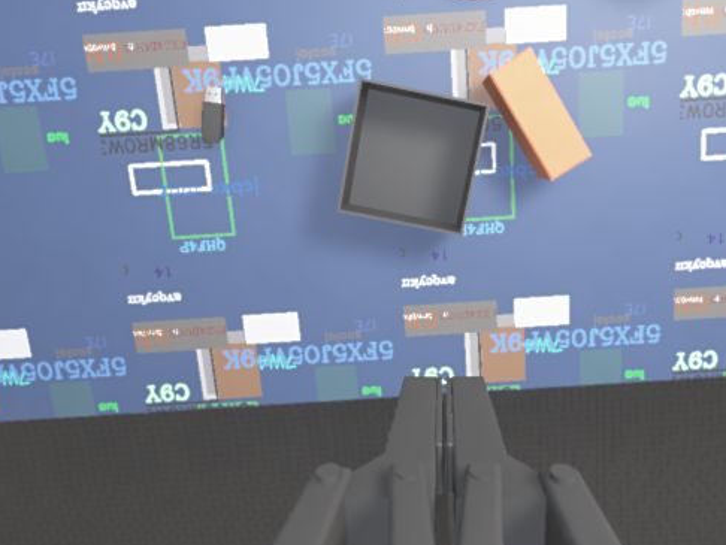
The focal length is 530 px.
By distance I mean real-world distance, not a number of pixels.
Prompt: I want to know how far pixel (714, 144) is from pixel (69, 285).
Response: ~56.4 cm

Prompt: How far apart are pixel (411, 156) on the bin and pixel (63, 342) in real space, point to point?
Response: The distance is about 34.9 cm.

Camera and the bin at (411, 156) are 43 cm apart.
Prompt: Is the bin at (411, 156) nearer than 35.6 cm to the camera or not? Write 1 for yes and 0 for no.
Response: 0

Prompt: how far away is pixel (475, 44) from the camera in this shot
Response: Depth: 40.7 cm.

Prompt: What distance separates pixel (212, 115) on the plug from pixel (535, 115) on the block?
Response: I get 25.4 cm.

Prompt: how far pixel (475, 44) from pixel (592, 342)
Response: It comes to 27.5 cm.

